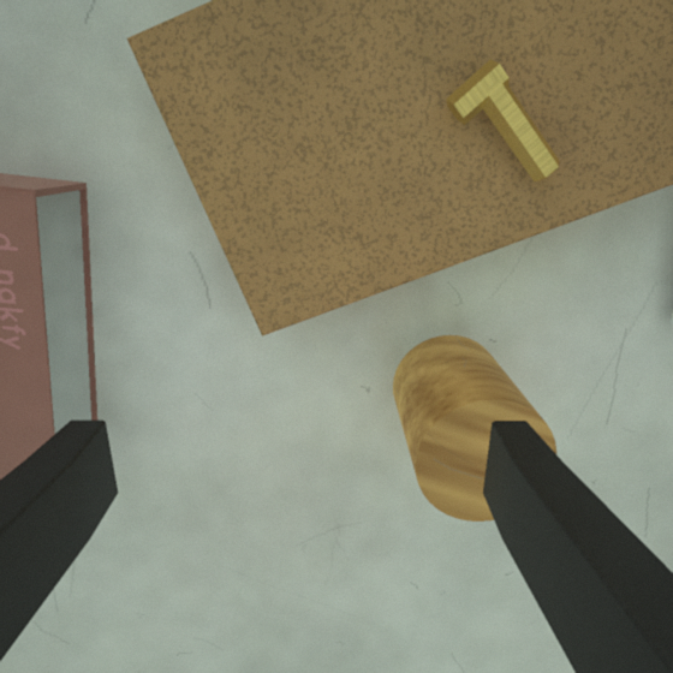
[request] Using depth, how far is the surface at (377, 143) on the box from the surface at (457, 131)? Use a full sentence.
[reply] In the real scene, the surface at (377, 143) on the box and the surface at (457, 131) are separated by 0.9 inches, point to point.
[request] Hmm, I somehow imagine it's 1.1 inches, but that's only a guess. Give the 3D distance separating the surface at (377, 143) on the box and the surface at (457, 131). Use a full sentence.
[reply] Measured point to point, the surface at (377, 143) on the box and the surface at (457, 131) are 0.9 inches apart.
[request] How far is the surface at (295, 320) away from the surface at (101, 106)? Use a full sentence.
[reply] A straight line from the surface at (295, 320) to the surface at (101, 106) would be 3.6 inches long.
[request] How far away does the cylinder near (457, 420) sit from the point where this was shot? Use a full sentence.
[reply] The distance from the camera to the cylinder near (457, 420) is 5.7 inches.
